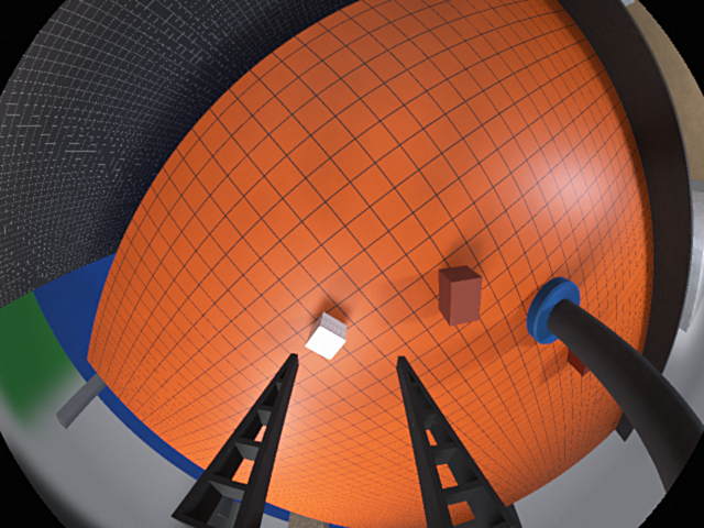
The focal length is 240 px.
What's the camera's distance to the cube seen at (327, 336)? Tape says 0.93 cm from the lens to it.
Roughly 21.6 cm. The 0.93 cm figure must have the wrong number or unit.
